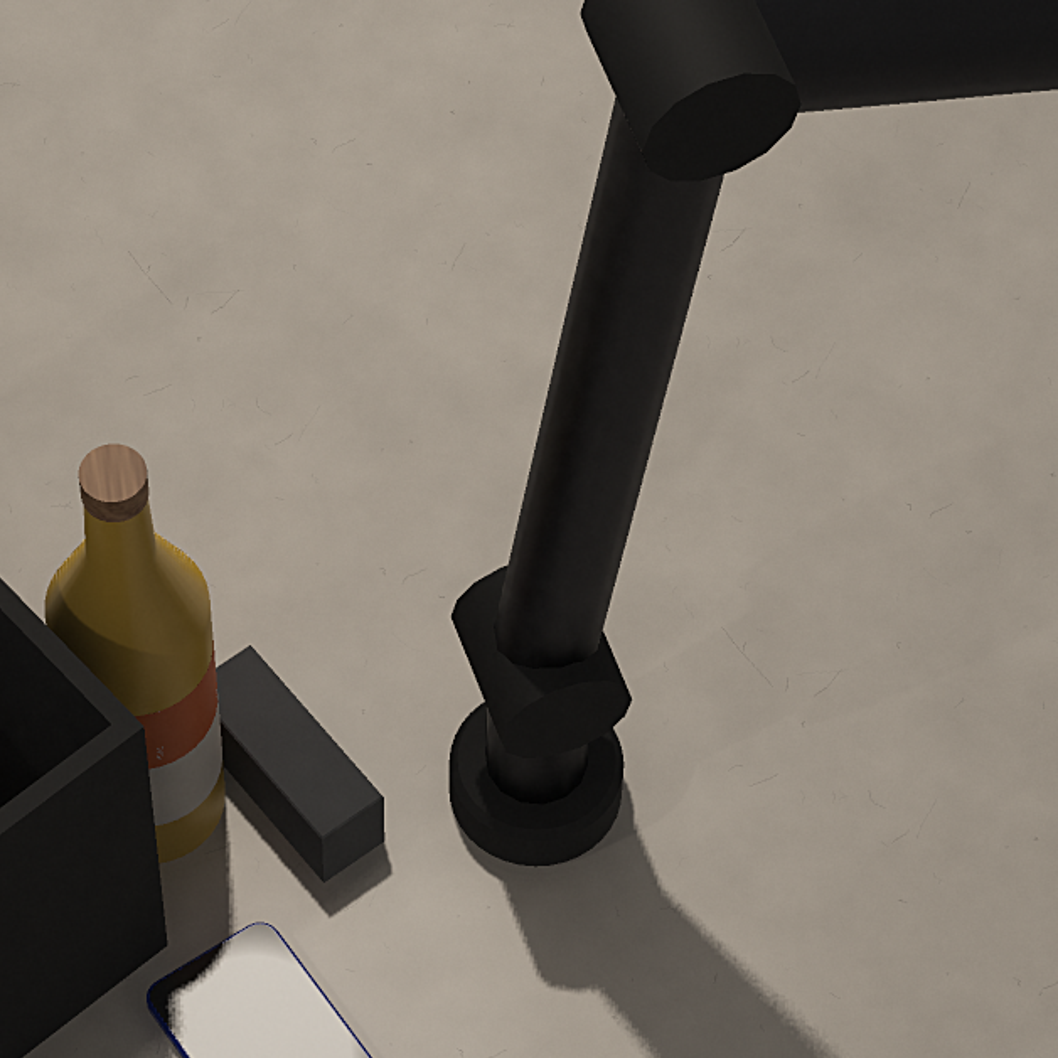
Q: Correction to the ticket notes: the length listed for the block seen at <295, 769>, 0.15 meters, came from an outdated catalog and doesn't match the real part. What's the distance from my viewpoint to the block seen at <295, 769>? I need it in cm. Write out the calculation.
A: Real size ≈ 11.0 cm
Opposite edges: (218, 682), (365, 853)
Size in the image = √((365 - 218)² + (853 - 682)²) = 225 px
Focal length ≈ 4710 px
Distance = focal length · real size / size in the image = 4710 · 11.0 / 225 = 230.3 cm
